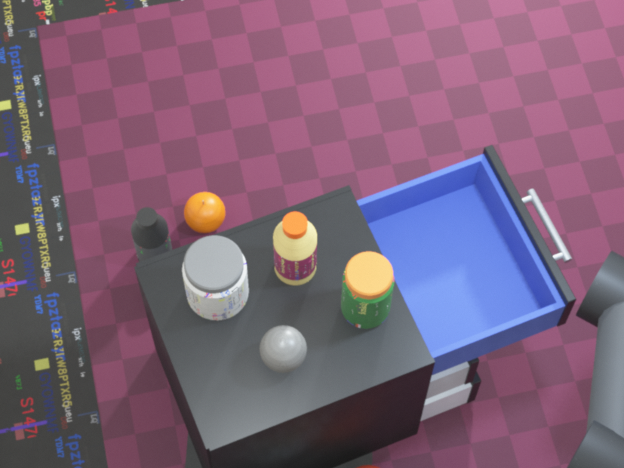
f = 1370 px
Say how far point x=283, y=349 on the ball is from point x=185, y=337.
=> Roughly 0.14 m.
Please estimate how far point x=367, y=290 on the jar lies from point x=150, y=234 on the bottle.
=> Roughly 0.46 m.
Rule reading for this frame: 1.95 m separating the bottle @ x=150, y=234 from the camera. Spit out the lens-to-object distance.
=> 1.95 m.
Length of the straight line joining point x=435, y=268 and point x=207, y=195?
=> Roughly 0.39 m.
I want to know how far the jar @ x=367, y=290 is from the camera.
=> Roughly 1.6 m.
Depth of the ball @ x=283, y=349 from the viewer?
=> Roughly 1.62 m.
